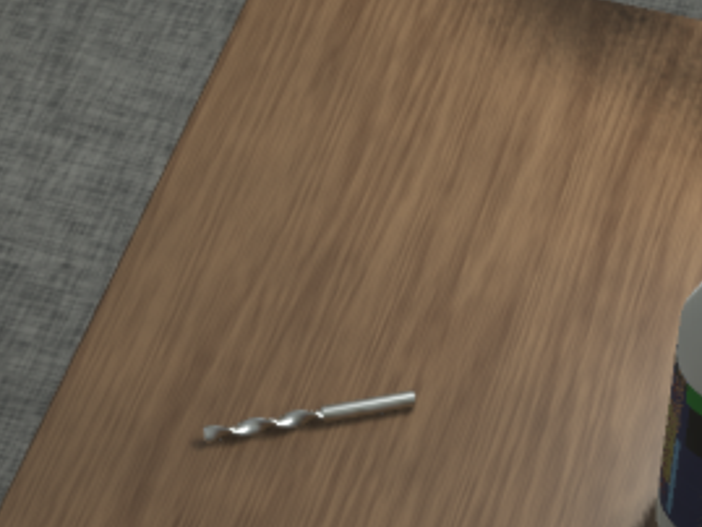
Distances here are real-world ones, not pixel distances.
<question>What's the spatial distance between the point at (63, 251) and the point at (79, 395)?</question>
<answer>About 0.88 metres.</answer>
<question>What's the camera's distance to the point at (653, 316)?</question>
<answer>Maybe 1.3 metres.</answer>
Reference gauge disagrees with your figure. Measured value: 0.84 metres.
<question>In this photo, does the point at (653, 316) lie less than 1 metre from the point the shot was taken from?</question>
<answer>yes</answer>
